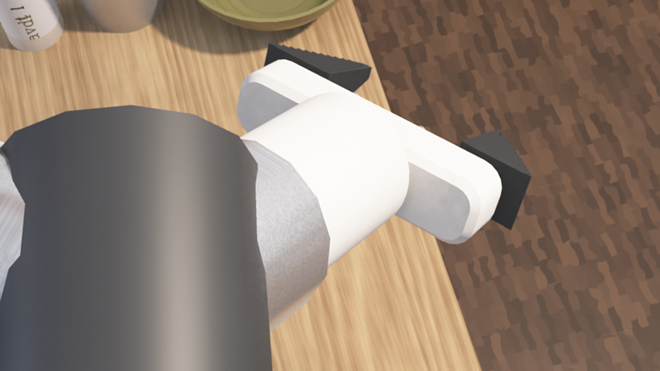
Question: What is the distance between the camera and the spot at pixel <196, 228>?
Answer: 354mm.

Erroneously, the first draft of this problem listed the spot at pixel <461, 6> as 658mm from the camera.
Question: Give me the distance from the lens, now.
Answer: 1614mm.

